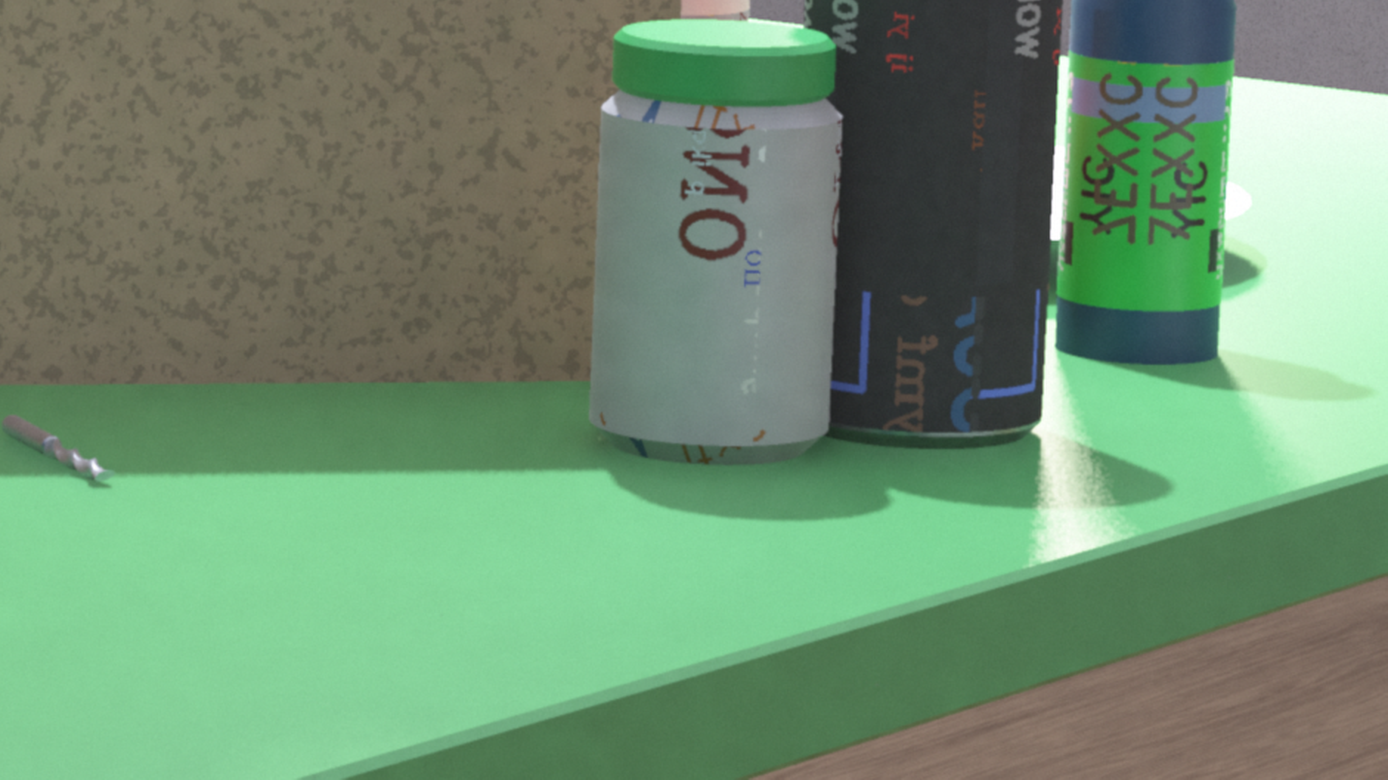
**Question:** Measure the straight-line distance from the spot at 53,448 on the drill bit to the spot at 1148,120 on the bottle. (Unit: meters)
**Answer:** 0.35 m

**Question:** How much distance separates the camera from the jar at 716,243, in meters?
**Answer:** 1.69 m

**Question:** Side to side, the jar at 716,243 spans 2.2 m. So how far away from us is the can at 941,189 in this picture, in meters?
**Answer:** 1.72 m

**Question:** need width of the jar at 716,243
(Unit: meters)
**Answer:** 2.2 m can't be right. It looks like about 0.06 m.

